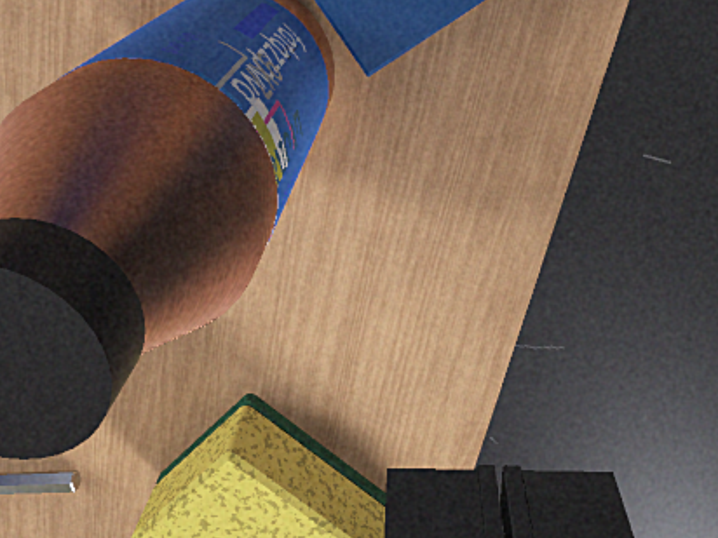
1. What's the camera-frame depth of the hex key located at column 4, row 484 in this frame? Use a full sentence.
Seen from the camera, the hex key located at column 4, row 484 lies at a depth of 314 mm.
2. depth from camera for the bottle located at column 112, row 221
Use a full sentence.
The bottle located at column 112, row 221 is at a depth of 119 mm.
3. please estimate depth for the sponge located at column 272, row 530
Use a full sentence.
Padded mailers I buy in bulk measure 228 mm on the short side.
The distance between the lens and the sponge located at column 272, row 530 is 275 mm.
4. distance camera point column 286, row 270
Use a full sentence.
The camera is separated from point column 286, row 270 by 268 mm.
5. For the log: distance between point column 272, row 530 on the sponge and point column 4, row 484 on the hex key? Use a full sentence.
A string stretched from point column 272, row 530 on the sponge to point column 4, row 484 on the hex key would measure 111 mm.
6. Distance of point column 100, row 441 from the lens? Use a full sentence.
The distance from the camera to point column 100, row 441 is 309 mm.
